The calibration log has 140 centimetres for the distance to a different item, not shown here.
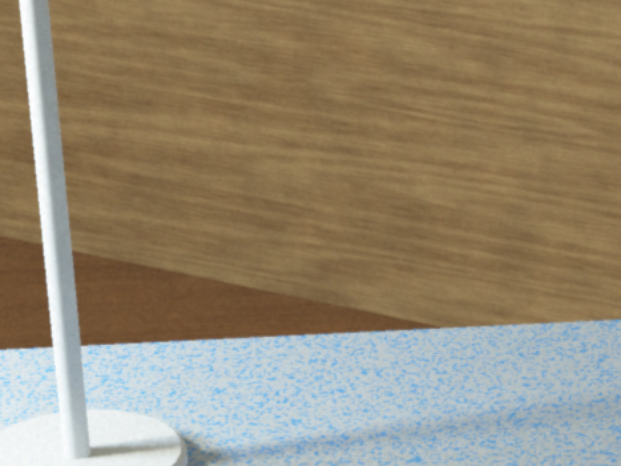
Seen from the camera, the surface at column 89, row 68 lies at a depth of 486 centimetres.
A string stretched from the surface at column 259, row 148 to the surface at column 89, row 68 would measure 26 centimetres.
